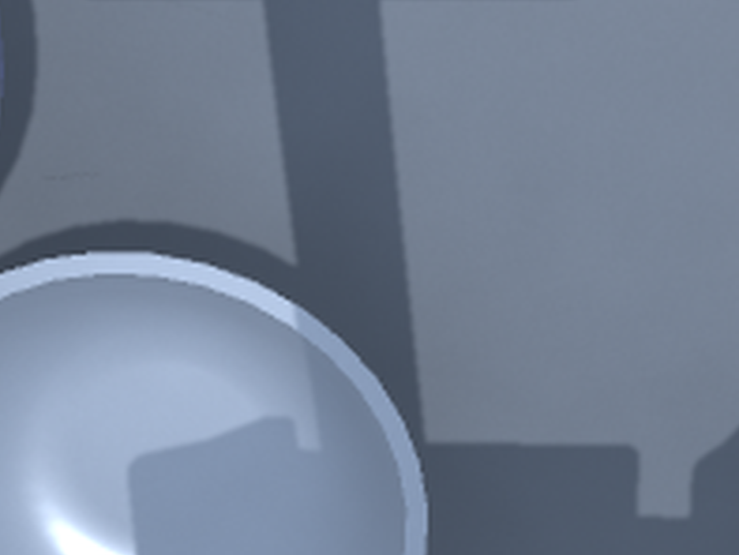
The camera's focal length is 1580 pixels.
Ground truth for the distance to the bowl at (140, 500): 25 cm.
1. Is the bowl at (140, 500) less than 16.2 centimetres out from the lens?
no
